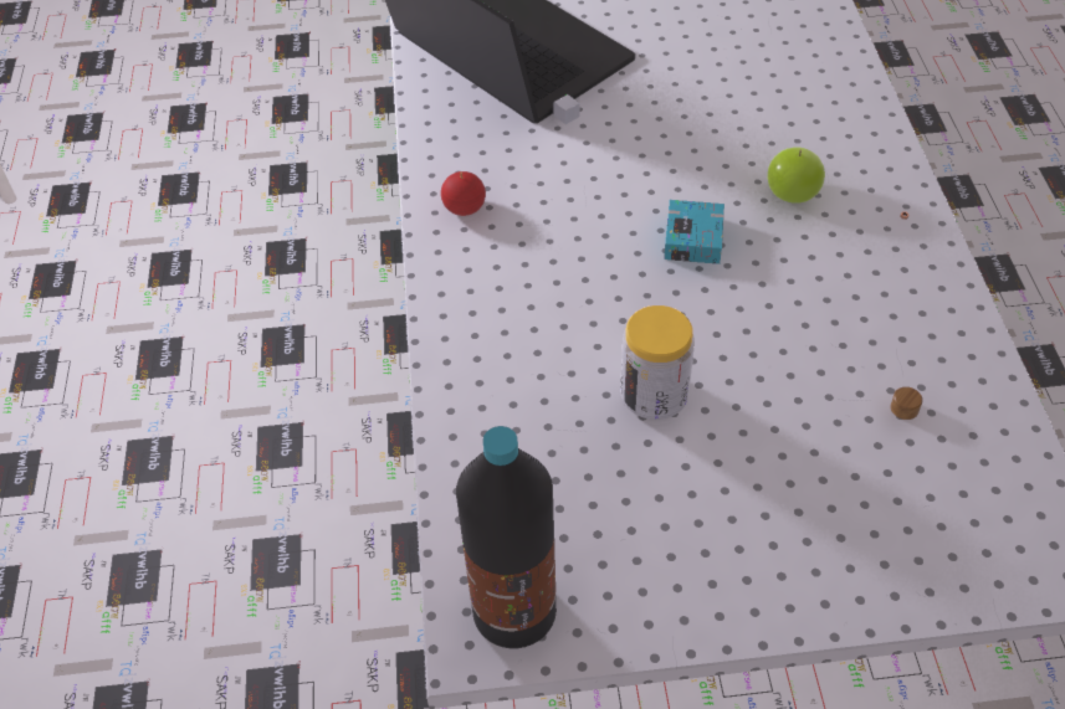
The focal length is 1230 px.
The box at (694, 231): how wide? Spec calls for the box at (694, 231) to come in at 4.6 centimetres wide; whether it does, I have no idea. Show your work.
Distance from the camera ≈ 159.1 cm
Edges: (666, 229), (722, 234)
Apparent span = sqrt((722 - 666)^2 + (234 - 229)^2) = 56 px
True span = distance from the camera * apparent span / focal length = 159.1 * 56 / 1230 = 7.2 cm
